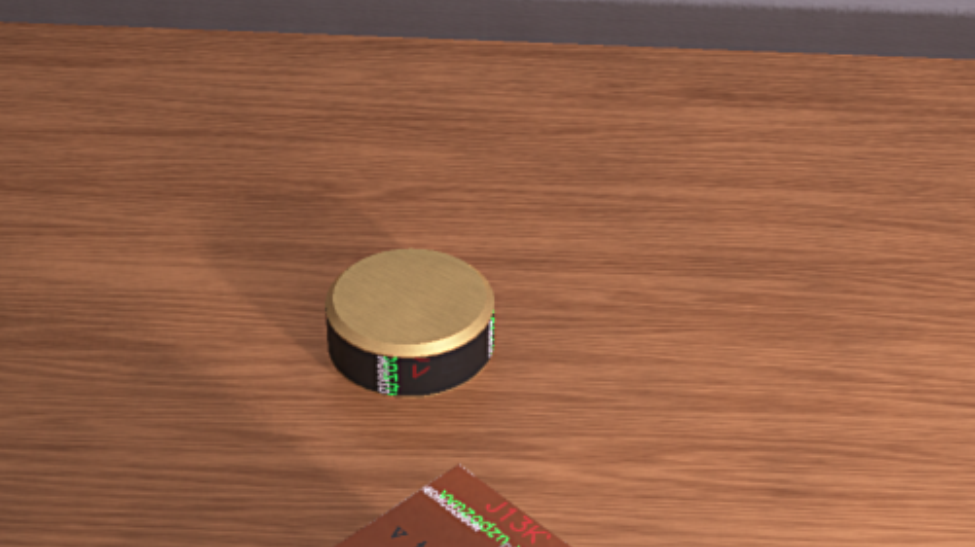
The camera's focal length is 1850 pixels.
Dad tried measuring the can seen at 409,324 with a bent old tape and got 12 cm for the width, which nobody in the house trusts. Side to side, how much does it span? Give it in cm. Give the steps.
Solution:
Distance ≈ 91.5 cm
Edge pixels: (327, 324), (493, 324)
Size in pixels = 493 - 327 = 166 px
Physical size = distance * size in pixels / focal length = 91.5 * 166 / 1850 = 8.2 cm
